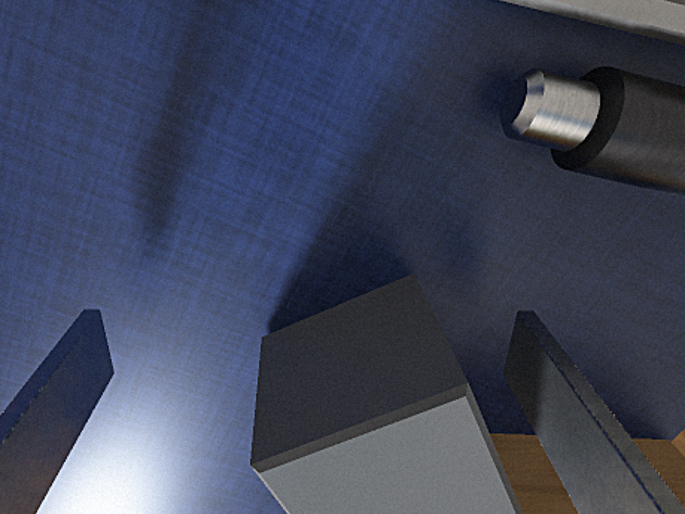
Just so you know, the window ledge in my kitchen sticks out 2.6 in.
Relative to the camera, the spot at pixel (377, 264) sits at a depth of 4.2 in.
